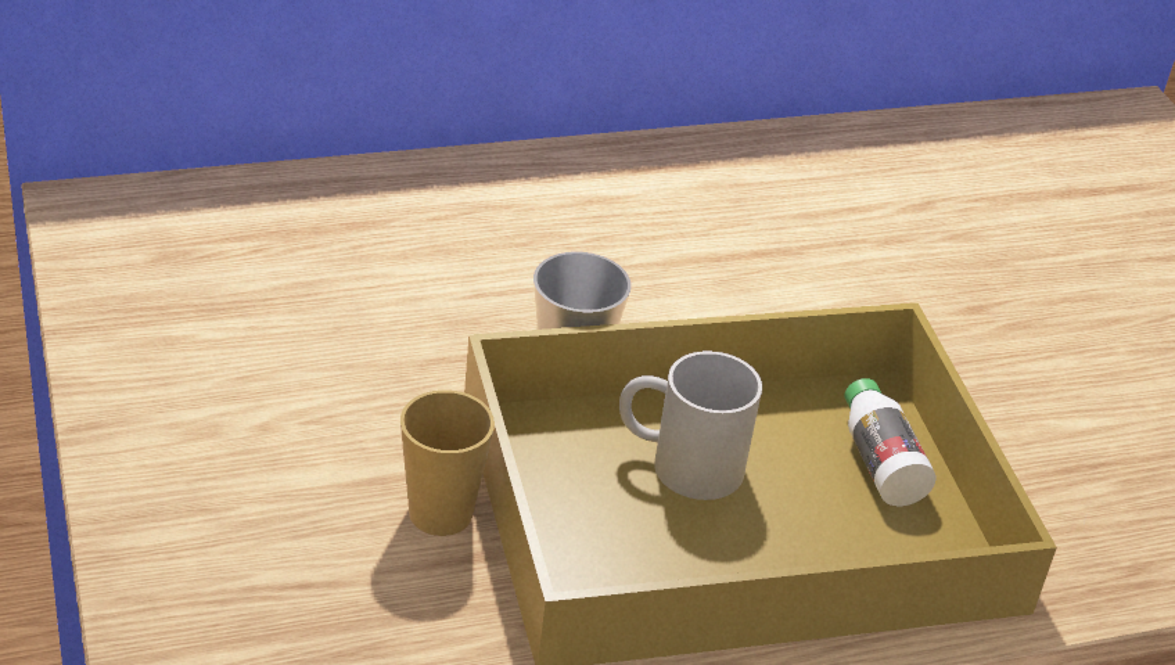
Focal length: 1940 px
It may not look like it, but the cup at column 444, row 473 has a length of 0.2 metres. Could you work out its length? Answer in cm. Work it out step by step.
Actual size = 20.0 cm (from the question)
There's nothing to calculate: the length is 20.0 cm.
